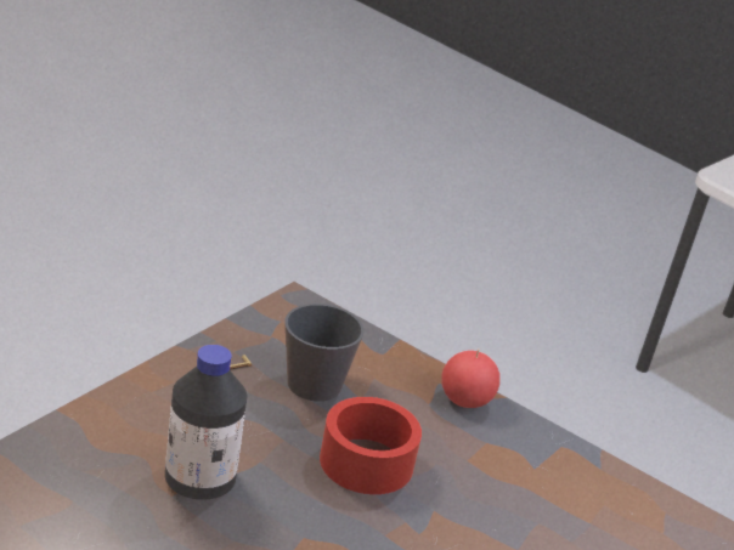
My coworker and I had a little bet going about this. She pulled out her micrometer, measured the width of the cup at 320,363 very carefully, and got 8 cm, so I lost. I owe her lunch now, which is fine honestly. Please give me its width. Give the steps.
Actual size = 8.0 cm (as stated)
Answer: 8.0 cm
